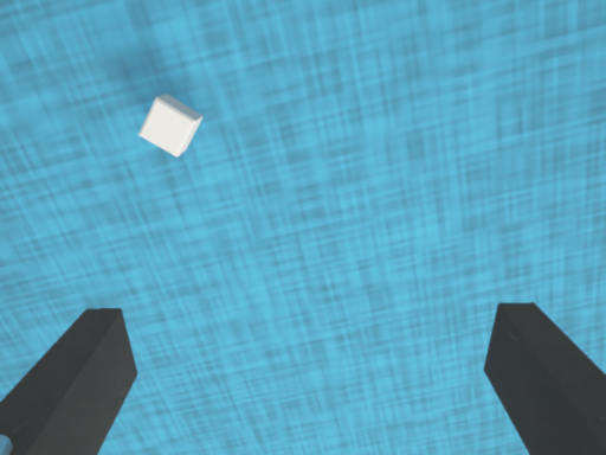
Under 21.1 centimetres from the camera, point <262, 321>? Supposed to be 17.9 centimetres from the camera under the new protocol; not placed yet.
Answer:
no
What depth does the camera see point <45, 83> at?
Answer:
The depth is 19.2 centimetres.
